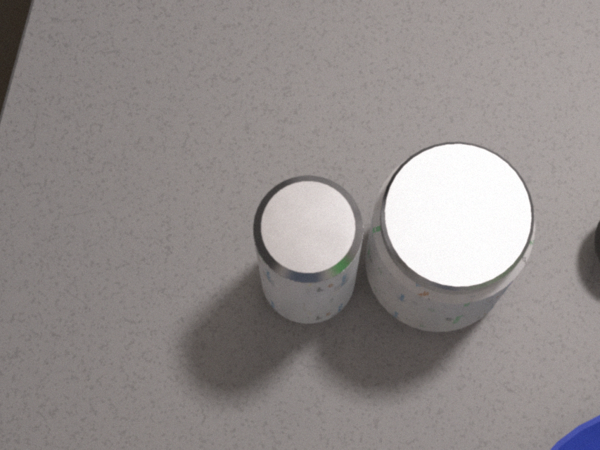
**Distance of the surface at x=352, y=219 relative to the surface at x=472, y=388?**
6.5 inches.

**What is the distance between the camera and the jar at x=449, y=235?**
27.1 inches.

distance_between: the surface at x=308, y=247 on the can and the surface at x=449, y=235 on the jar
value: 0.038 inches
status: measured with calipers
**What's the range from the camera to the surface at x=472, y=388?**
31.1 inches.

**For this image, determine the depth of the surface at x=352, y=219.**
26.6 inches.

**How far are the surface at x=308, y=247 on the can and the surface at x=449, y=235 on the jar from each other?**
I think there's been a mix-up: it looks like 2.8 inches, not 0.038 inches.

